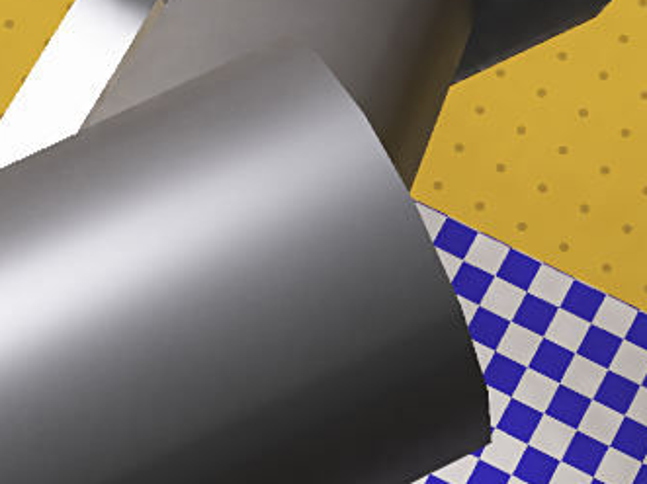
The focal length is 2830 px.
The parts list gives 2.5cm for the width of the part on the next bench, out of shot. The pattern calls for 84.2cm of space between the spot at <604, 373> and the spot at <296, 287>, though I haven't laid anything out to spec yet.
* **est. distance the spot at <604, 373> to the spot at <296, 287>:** 61.4cm
